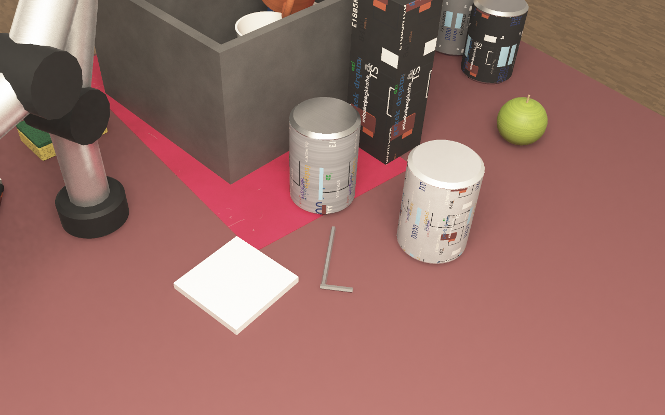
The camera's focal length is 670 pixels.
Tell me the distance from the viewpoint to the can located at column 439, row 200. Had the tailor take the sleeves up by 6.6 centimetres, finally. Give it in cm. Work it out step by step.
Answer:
Actual span ≈ 12.5 cm
Edges: (422, 261), (452, 141)
Span in the image = √((452 − 422)² + (261 − 141)²) = 124 px
Distance from the camera = focal length × actual span ÷ span in the image = 670 × 12.5 ÷ 124 = 67.5 cm
